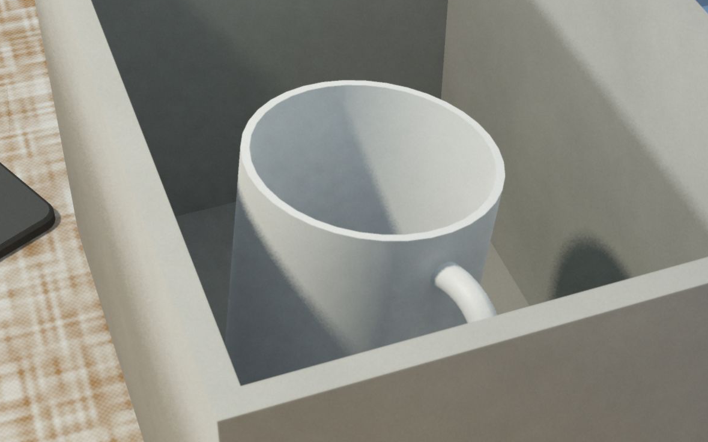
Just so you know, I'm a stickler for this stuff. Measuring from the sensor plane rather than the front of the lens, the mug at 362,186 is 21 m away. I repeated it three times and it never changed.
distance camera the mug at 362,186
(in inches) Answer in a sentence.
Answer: Roughly 21 inches. The 21 m figure must have the wrong number or unit.
